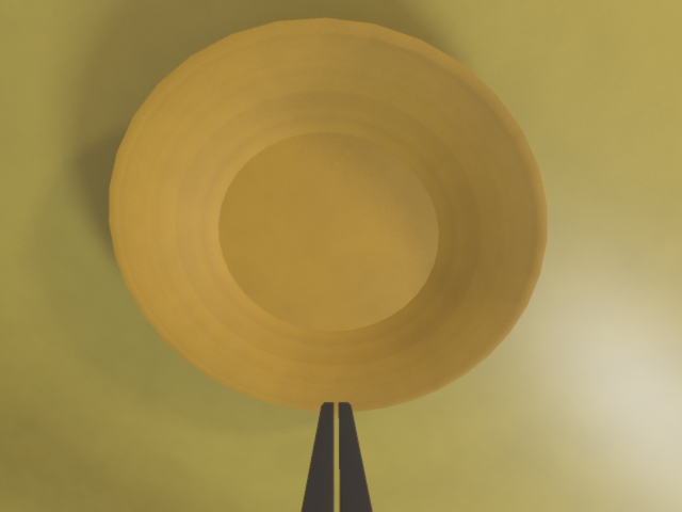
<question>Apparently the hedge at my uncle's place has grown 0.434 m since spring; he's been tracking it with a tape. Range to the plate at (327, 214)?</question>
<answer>Around 0.169 m.</answer>
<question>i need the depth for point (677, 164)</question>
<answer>Around 0.156 m.</answer>
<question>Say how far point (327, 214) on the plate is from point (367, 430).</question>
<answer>Around 0.14 m.</answer>
